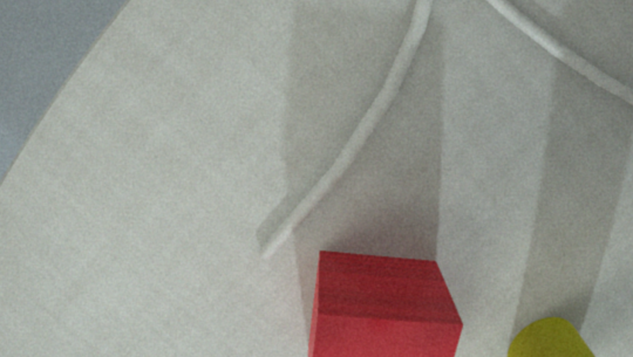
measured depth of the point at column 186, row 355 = 8.2 inches
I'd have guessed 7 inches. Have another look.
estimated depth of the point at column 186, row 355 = 8.2 inches
